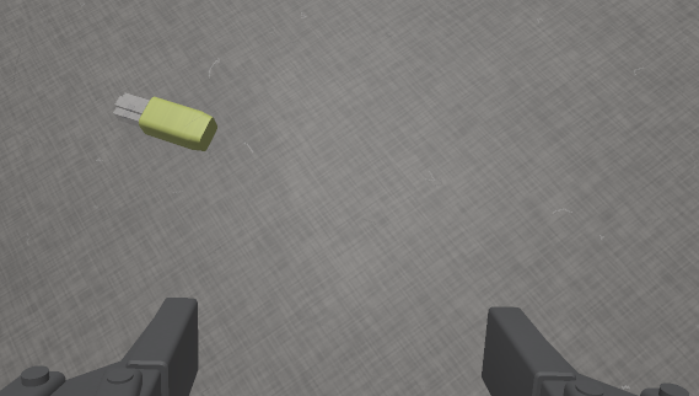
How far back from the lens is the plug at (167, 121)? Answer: Approx. 252 mm.
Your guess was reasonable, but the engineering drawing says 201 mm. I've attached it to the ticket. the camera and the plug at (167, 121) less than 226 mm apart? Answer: Yes.
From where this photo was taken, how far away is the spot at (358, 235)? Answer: Approx. 193 mm.
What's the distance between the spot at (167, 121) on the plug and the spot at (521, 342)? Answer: Approx. 147 mm.
